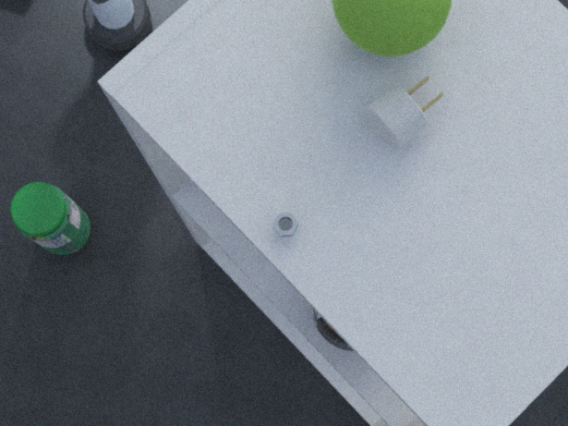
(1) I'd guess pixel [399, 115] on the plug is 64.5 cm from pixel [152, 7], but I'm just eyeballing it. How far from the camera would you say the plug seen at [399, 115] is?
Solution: 60.4 cm
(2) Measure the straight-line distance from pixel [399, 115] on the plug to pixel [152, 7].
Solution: 77.6 cm
